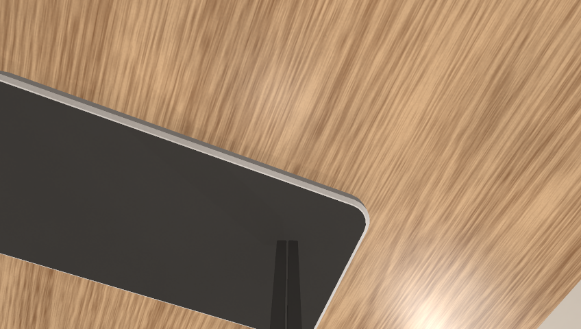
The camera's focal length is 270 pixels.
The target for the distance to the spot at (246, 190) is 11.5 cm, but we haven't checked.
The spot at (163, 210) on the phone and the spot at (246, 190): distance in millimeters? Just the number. 34
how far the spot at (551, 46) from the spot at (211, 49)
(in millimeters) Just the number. 120
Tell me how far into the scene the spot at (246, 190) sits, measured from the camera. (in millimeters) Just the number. 104
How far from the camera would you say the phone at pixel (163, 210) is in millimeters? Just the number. 106
